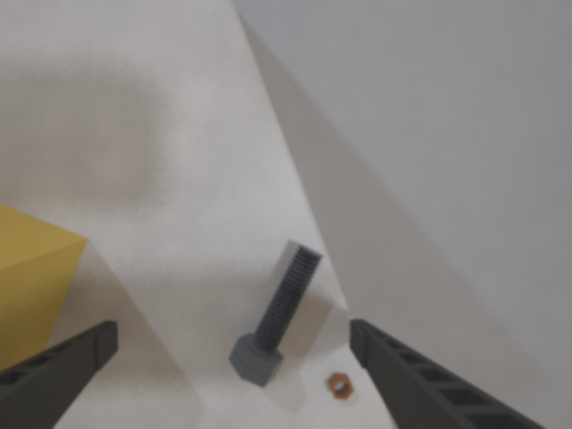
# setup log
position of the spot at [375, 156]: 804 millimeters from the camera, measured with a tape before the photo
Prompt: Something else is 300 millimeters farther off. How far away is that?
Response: It works out to 1104 millimeters.

